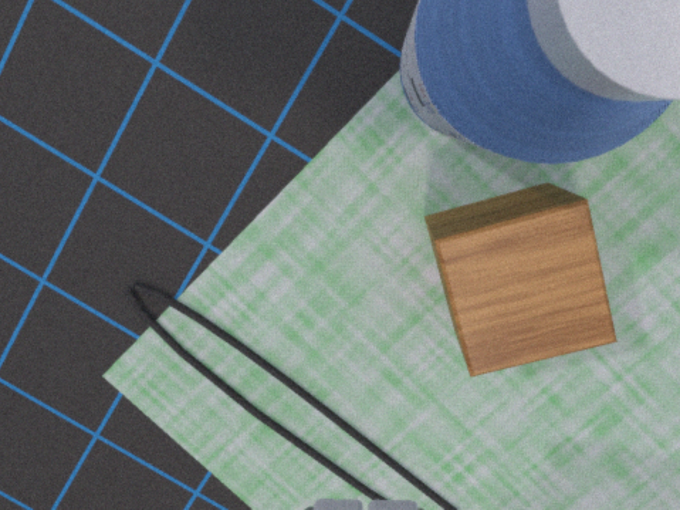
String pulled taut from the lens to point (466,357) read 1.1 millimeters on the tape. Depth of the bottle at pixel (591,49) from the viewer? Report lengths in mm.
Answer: Close to 68 millimeters.
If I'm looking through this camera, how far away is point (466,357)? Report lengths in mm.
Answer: I think there's been a mix-up: it looks like 202 millimeters, not 1.1 millimeters.
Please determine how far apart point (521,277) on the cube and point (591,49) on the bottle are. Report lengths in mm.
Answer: About 133 millimeters, straight-line.
